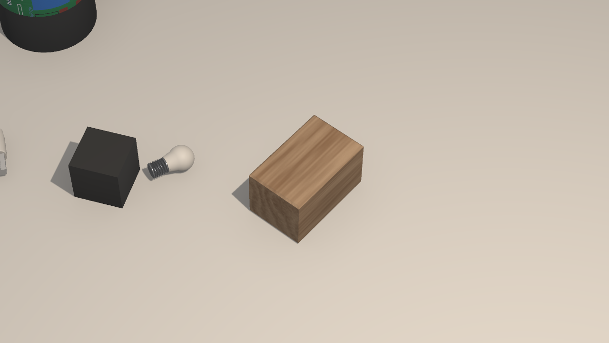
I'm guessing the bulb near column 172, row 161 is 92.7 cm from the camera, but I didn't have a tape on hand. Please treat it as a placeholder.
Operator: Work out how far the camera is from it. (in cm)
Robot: 99.4 cm
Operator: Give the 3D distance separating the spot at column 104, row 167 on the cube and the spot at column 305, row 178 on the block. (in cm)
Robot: 14.1 cm
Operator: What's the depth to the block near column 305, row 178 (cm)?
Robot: 95.1 cm
